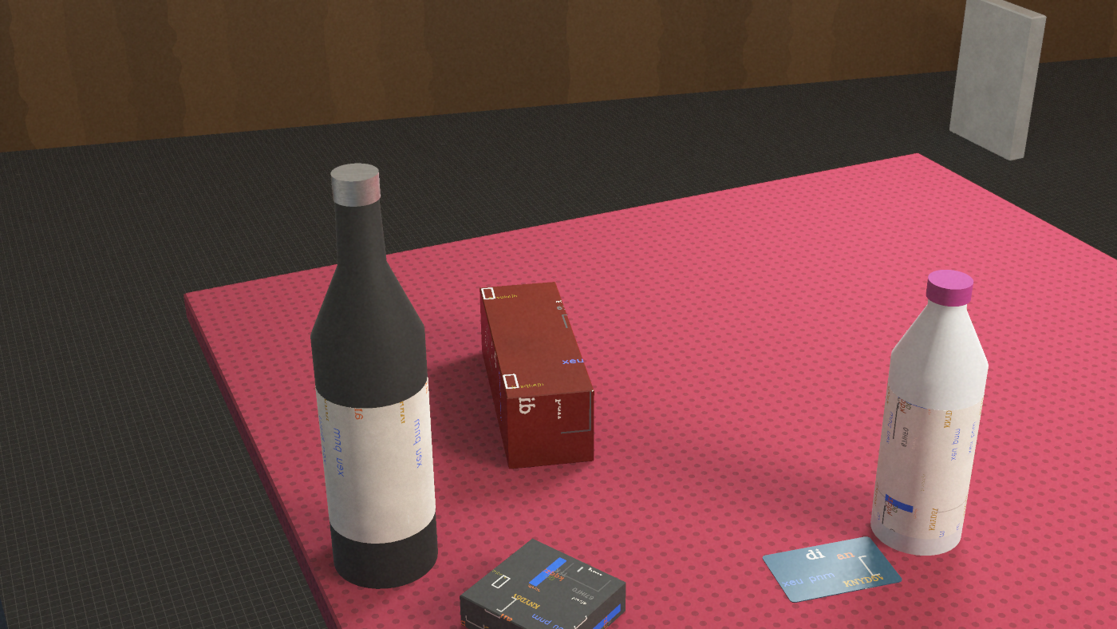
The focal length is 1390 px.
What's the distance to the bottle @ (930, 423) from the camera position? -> 95.7 centimeters
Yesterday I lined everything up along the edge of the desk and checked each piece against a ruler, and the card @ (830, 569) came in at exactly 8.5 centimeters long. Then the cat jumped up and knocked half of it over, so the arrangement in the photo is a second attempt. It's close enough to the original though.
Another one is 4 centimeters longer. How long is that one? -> 12.5 centimeters
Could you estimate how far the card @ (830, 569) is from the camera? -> 98.9 centimeters
